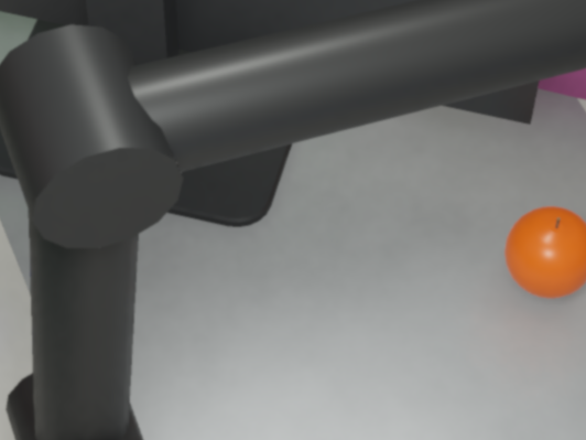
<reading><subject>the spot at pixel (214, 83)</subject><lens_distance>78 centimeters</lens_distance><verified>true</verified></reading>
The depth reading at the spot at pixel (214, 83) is 78 centimeters.
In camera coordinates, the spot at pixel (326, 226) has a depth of 126.1 centimeters.
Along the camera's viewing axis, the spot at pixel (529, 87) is 117.8 centimeters out.
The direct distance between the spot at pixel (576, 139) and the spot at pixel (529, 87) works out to 14.6 centimeters.
